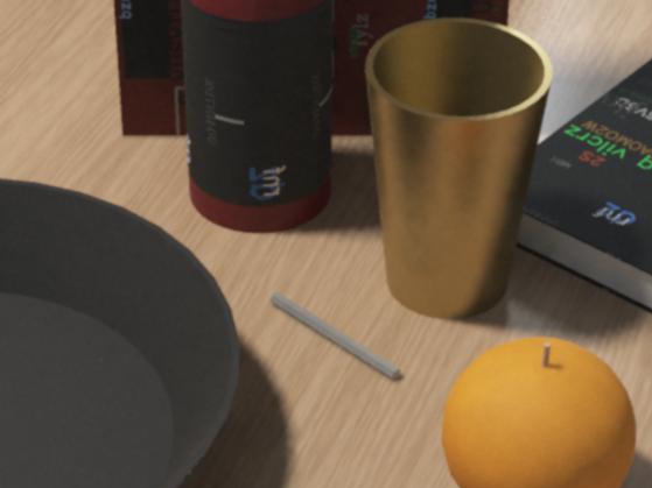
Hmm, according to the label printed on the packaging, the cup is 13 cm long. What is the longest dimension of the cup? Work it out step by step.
Actual size ≈ 13.0 cm (from the question)
So the length is 13.0 cm.
